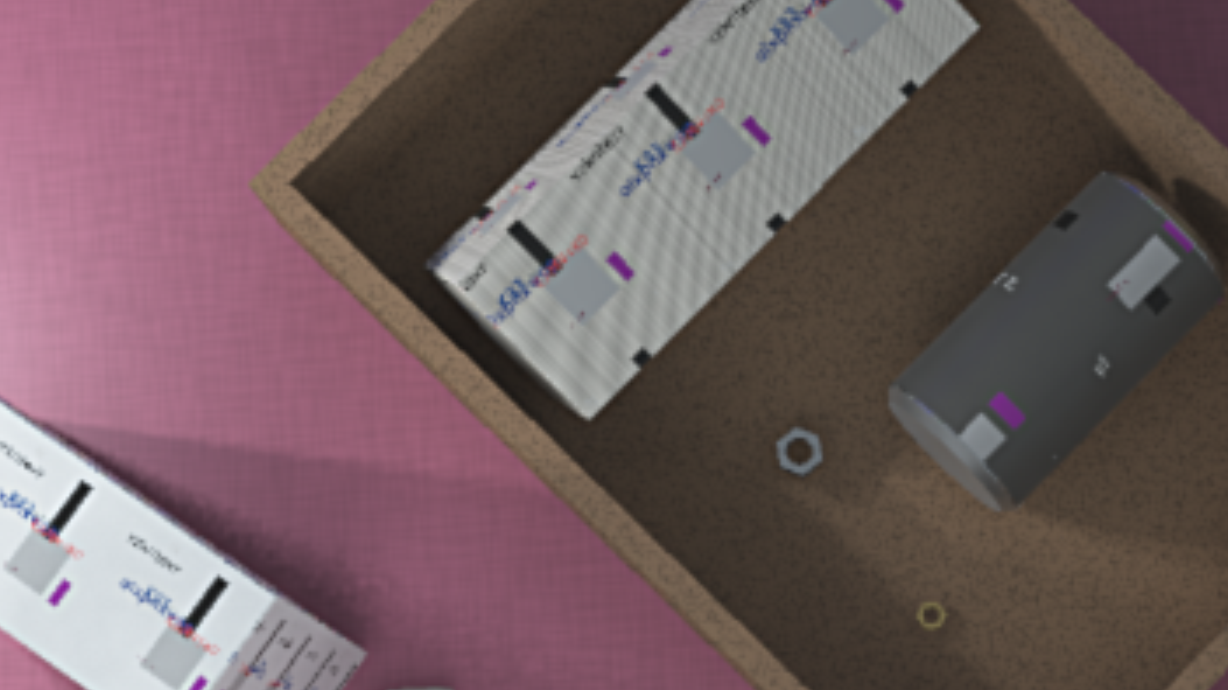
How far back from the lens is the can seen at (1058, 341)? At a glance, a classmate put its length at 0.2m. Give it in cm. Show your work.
Real span ≈ 12.6 cm
Endpoints: (938, 463), (1177, 217)
Span in pixels = √((1177 - 938)² + (463 - 217)²) = 343 px
Focal length ≈ 3520 px
Distance = focal length × real span / span in pixels = 3520 × 12.6 / 343 = 129.3 cm
